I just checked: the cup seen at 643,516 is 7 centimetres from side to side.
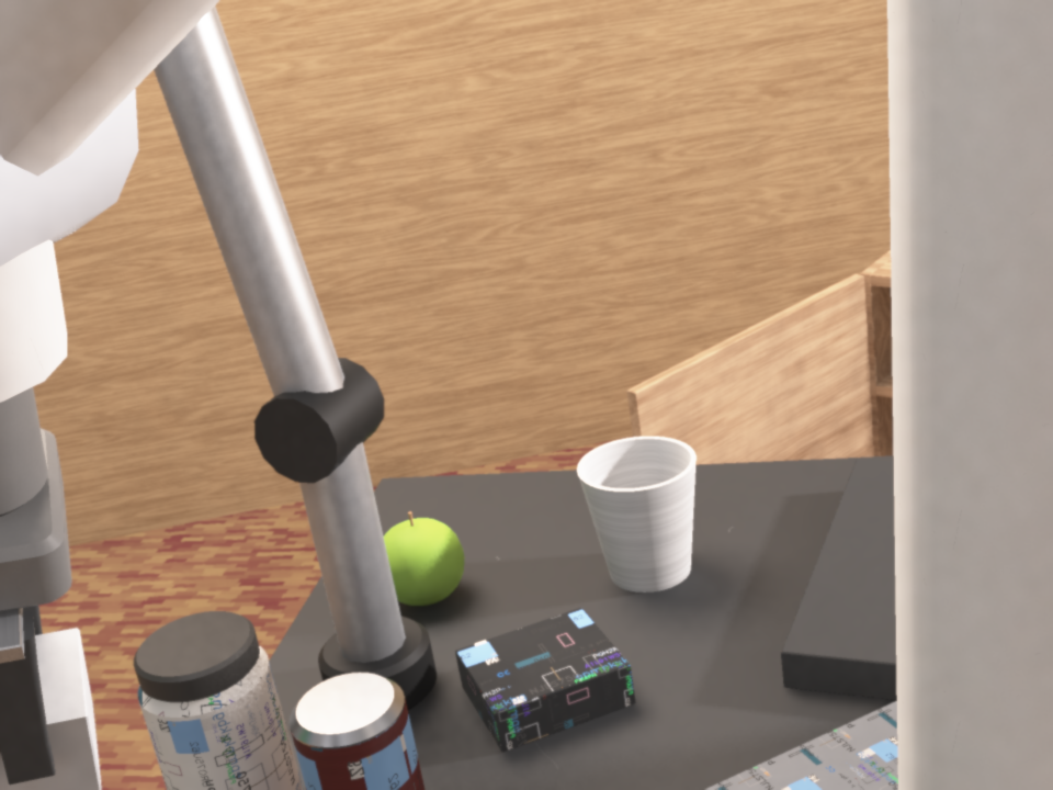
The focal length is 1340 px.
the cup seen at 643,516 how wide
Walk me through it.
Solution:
Real size ≈ 7.0 cm (your figure)
So the width is 7.0 cm.
